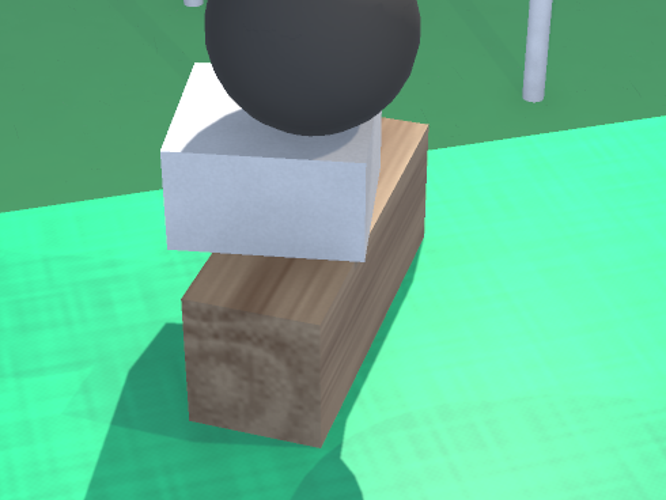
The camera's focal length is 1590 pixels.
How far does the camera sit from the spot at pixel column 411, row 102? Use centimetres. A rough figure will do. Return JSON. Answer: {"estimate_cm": 205}
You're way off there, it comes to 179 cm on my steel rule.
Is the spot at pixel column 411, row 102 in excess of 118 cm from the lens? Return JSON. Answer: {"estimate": true}
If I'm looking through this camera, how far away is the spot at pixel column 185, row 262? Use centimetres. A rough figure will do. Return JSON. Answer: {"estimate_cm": 34}
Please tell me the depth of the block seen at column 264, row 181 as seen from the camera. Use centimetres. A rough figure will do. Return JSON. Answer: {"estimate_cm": 28}
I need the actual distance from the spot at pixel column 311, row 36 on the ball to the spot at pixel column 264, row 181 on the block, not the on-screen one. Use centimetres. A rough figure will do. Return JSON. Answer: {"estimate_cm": 3}
